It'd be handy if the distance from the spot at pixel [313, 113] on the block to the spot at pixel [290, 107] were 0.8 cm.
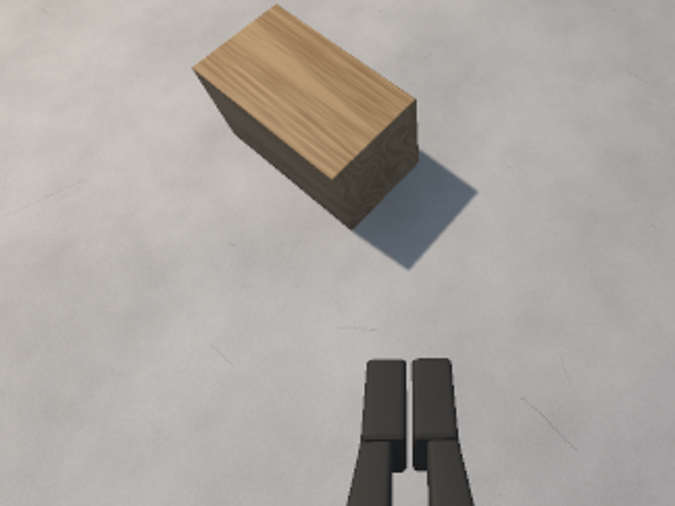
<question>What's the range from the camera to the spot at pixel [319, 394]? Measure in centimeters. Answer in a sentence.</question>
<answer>Its depth is about 19.1 centimetres.</answer>
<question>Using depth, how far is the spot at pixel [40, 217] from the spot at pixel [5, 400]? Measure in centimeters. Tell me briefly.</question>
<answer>Around 7.2 centimetres, point to point.</answer>
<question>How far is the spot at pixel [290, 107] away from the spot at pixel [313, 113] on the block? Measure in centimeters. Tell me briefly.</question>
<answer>Straight line: 0.9 centimetres.</answer>
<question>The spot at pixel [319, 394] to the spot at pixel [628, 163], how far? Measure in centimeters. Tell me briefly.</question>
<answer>Close to 15.7 centimetres.</answer>
